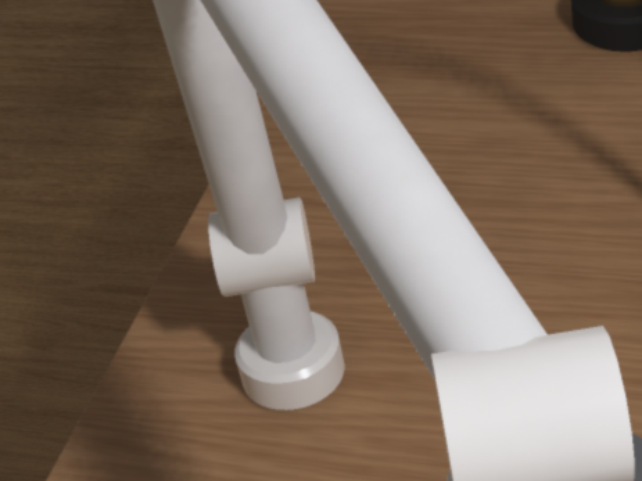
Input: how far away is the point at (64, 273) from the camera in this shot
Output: It's 2657 millimeters away.
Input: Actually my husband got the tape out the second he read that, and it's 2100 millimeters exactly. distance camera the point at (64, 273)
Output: 2100 millimeters, going by the figure you gave.
